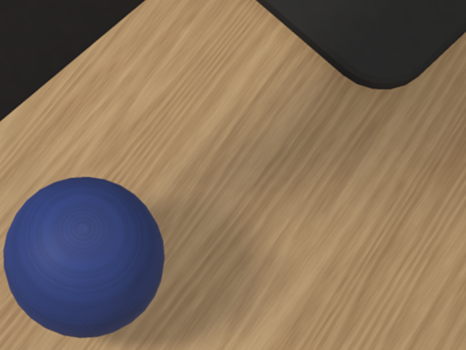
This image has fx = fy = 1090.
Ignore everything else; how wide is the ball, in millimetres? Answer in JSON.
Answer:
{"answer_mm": 64}
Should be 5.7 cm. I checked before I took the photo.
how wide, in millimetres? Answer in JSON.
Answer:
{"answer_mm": 57}
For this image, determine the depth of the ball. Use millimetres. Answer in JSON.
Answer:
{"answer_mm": 370}
